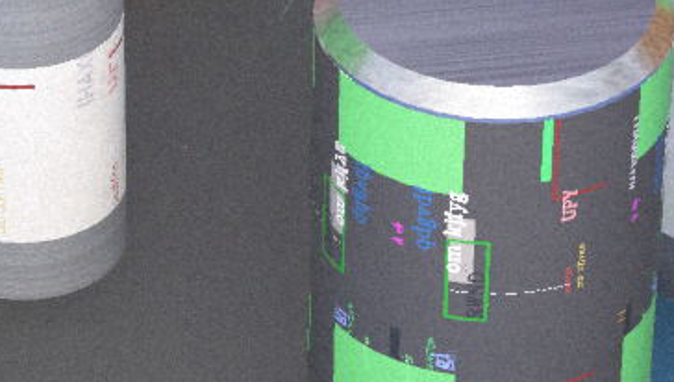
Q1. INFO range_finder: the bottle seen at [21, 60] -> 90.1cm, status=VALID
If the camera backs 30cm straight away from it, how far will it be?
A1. 120.1cm

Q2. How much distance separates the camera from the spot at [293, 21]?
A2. ~102cm

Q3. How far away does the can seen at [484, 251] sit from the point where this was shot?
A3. ~80.7cm

